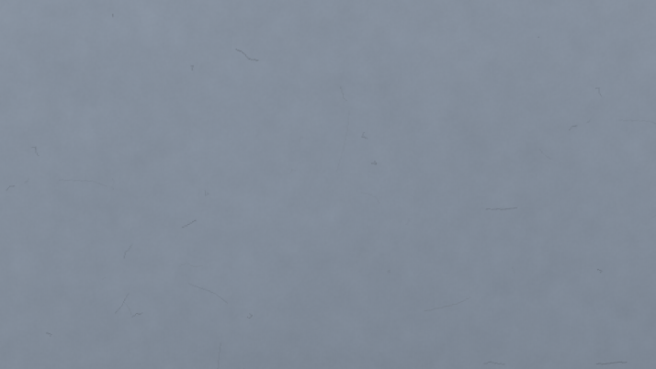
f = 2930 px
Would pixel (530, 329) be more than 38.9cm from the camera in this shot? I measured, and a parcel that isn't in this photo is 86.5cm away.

Yes.

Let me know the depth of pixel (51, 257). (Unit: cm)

54cm.

